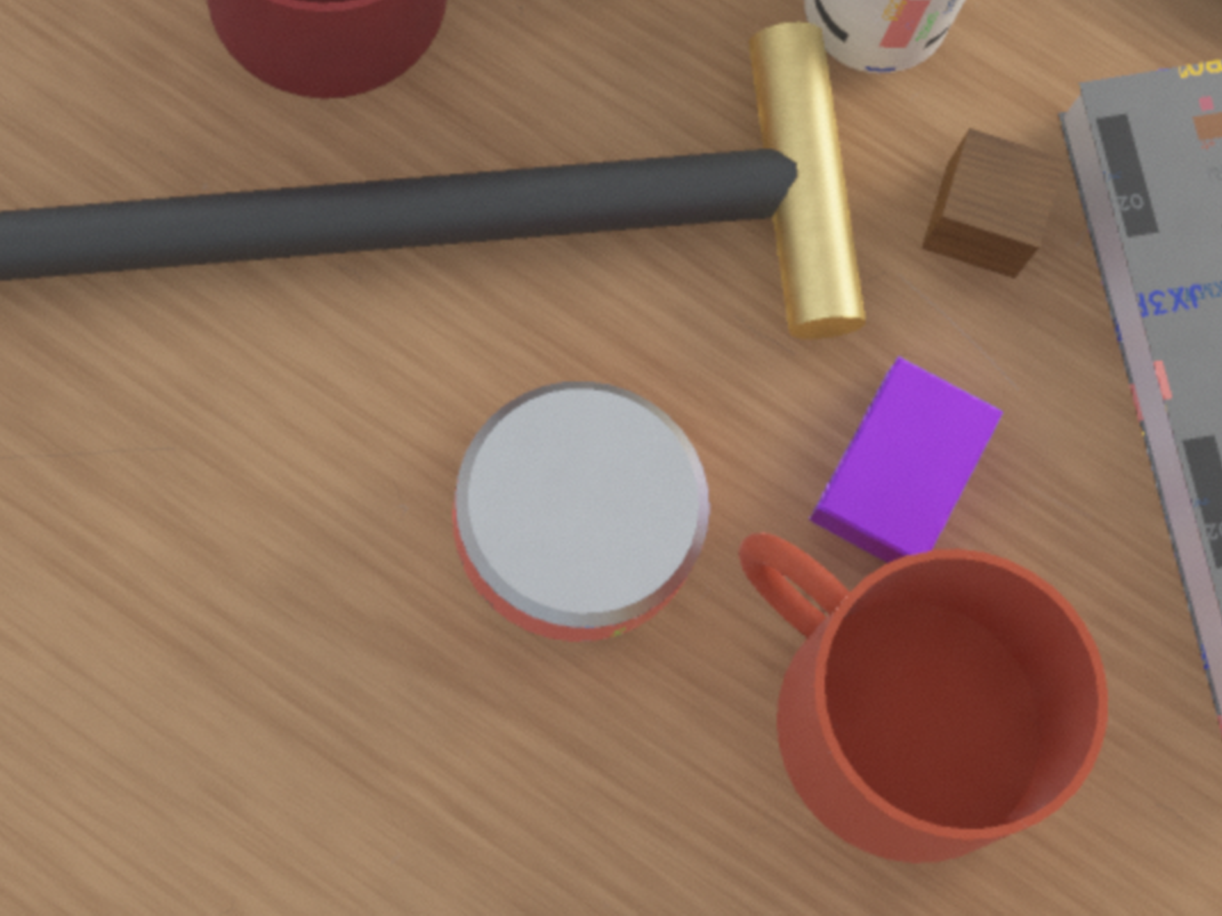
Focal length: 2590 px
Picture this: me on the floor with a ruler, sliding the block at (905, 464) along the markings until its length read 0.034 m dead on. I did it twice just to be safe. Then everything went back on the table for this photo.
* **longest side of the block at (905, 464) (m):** 0.034
